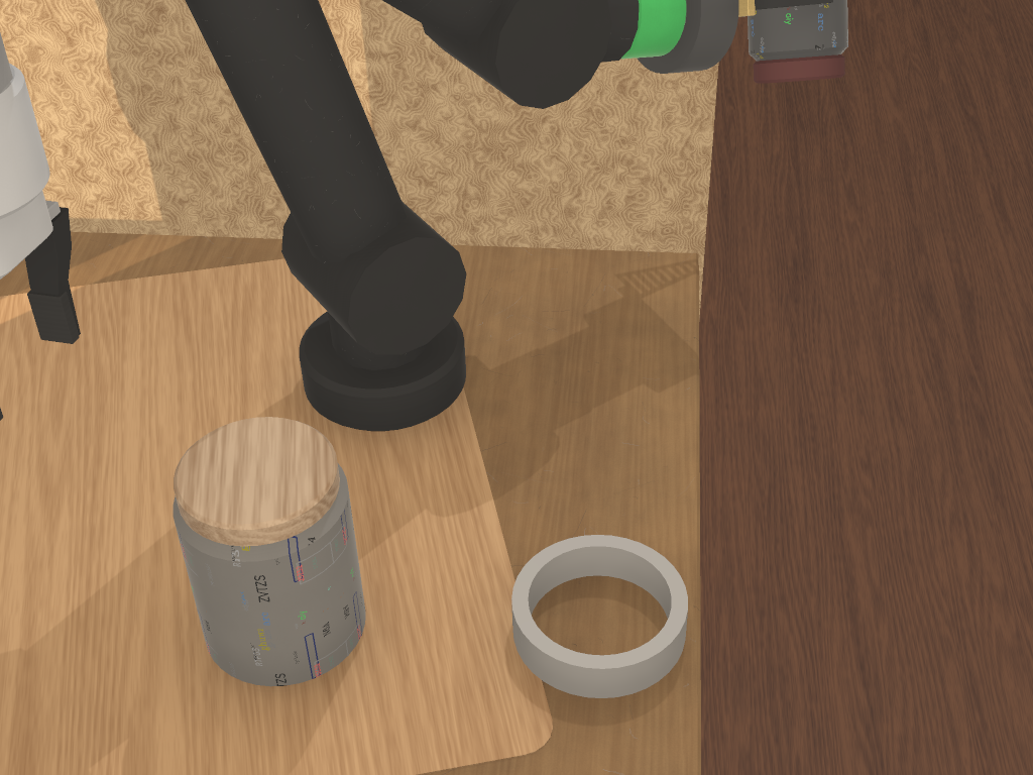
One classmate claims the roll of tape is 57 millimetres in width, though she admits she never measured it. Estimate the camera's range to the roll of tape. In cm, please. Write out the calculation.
Physical size ≈ 9.1 cm
Opposite edges: (512, 616), (686, 616)
Apparent size = 686 − 512 = 174 px
Focal length ≈ 1410 px
Depth = focal length × physical size ÷ apparent size = 1410 × 9.1 ÷ 174 = 73.7 cm
